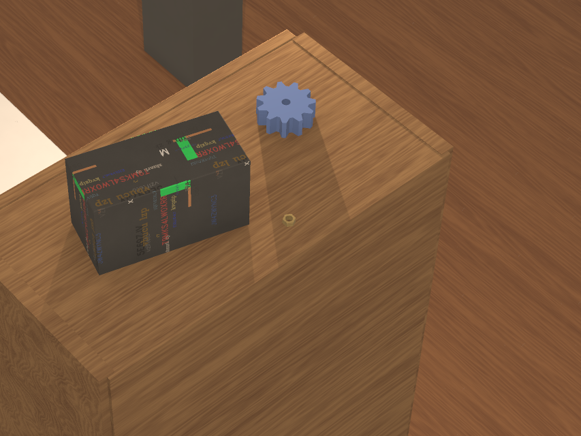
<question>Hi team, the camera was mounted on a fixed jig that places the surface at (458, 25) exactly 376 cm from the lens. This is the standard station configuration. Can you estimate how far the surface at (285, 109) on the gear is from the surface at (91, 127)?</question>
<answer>~215 cm.</answer>
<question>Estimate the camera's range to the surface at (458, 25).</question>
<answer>376 cm.</answer>
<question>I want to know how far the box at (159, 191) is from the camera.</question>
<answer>~125 cm.</answer>
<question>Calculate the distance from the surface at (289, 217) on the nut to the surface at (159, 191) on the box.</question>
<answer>~13 cm.</answer>
